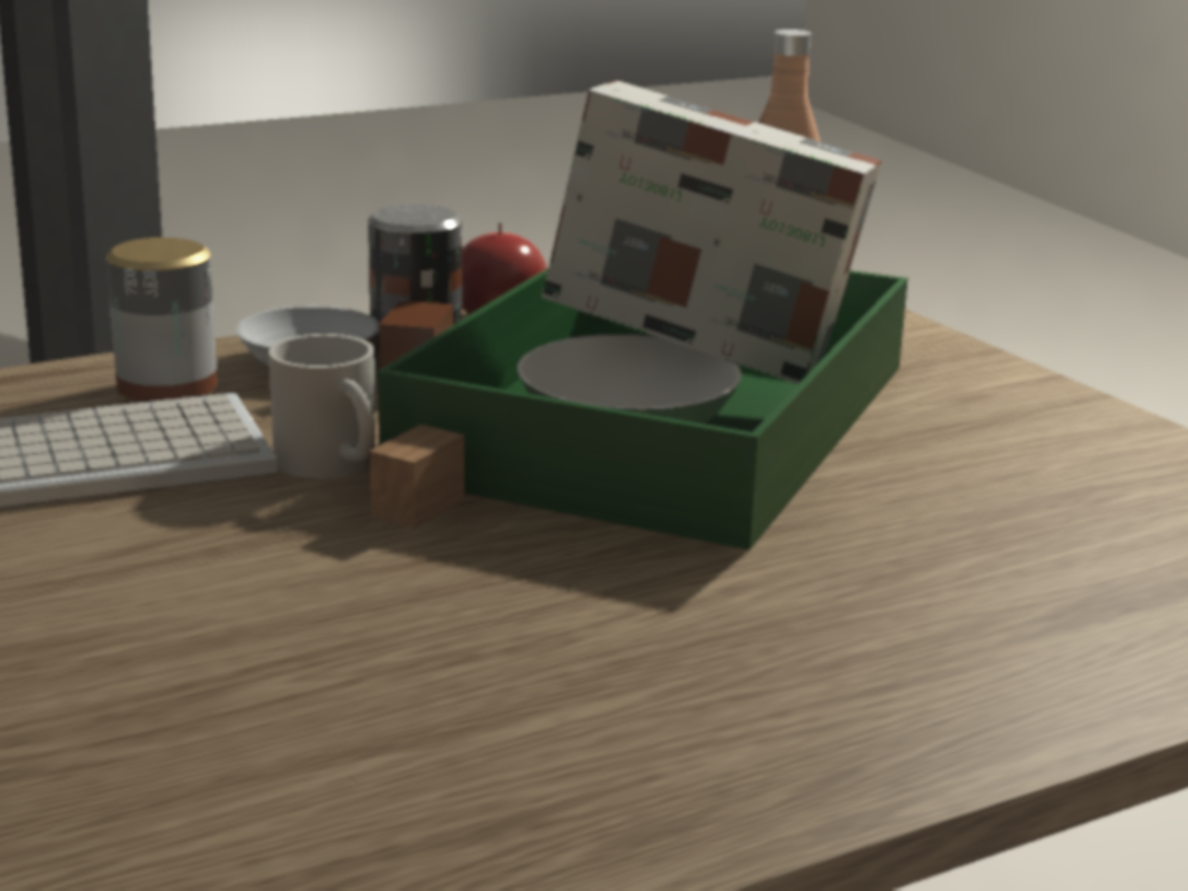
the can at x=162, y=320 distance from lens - 1291mm
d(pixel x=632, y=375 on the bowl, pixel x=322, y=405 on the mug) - 264mm
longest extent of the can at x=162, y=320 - 119mm
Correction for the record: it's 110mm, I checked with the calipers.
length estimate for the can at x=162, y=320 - 110mm
